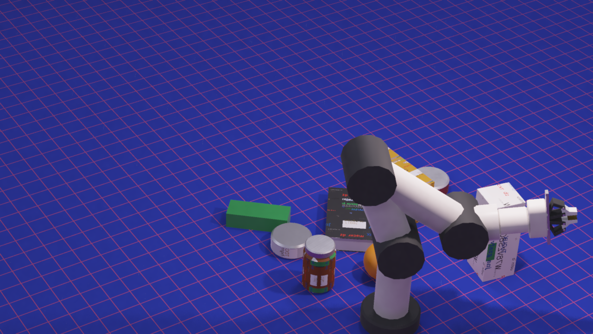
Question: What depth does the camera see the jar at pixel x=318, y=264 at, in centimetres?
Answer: The jar at pixel x=318, y=264 sits about 254 centimeters away.

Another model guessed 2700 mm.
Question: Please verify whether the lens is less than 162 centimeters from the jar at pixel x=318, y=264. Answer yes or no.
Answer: No

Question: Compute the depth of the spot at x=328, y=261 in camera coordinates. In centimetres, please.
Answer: 254 centimeters.

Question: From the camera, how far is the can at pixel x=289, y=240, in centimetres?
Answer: 267 centimeters.

